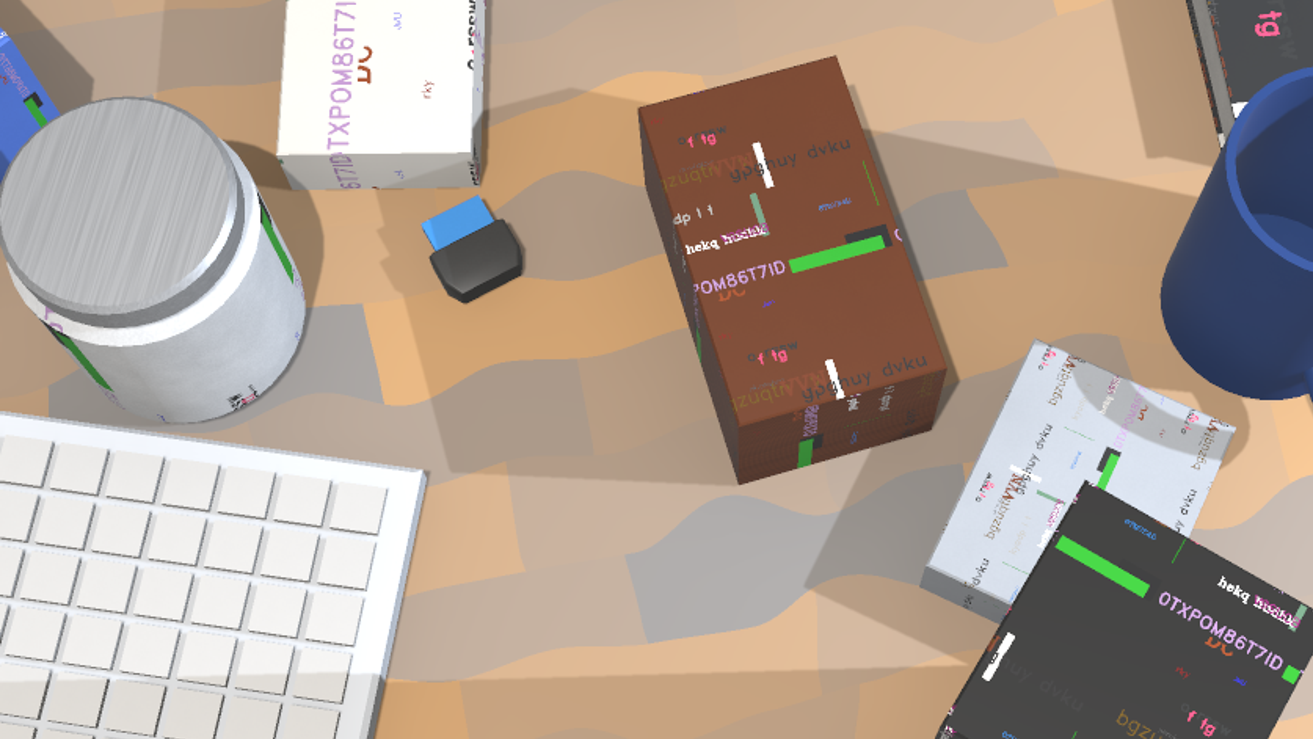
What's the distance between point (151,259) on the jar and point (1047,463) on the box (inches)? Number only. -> 11.5
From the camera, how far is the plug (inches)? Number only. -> 28.6
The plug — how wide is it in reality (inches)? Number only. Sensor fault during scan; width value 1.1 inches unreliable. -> 1.2
